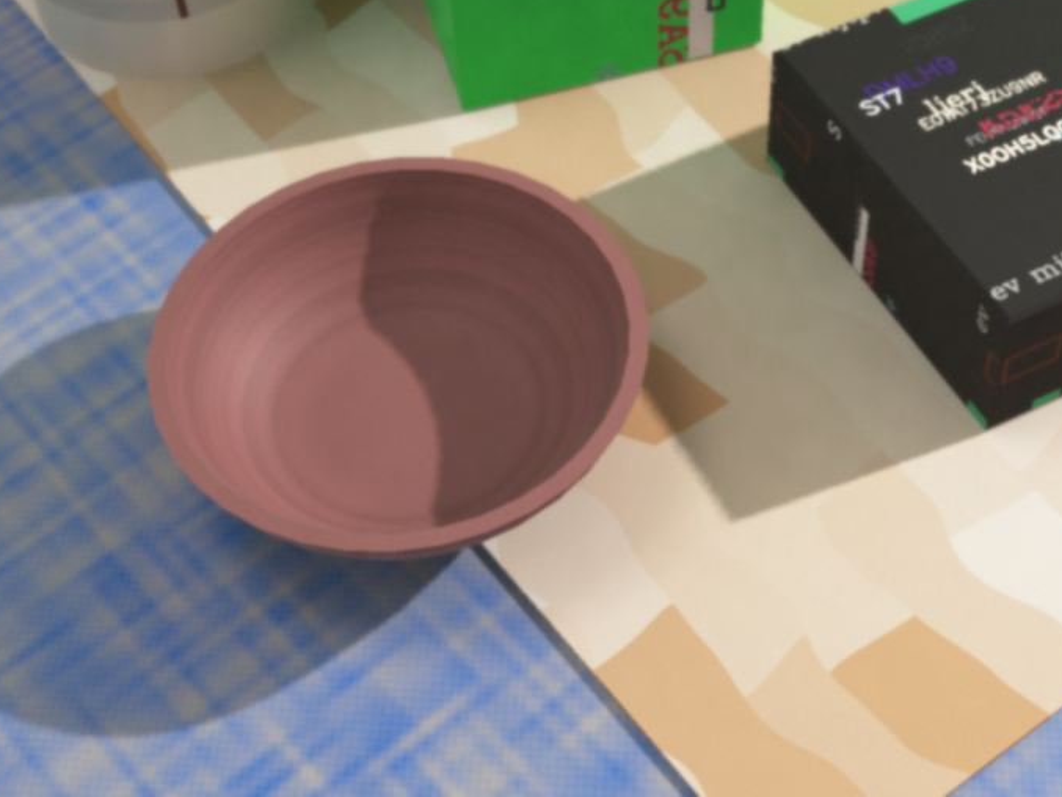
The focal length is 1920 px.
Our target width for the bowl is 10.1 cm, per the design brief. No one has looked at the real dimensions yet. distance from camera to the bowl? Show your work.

Physical span ≈ 7.9 cm
Edge pixels: (148, 358), (647, 358)
Apparent span = 647 - 148 = 499 px
Distance = focal length · physical span / apparent span = 1920 · 7.9 / 499 = 30.4 cm
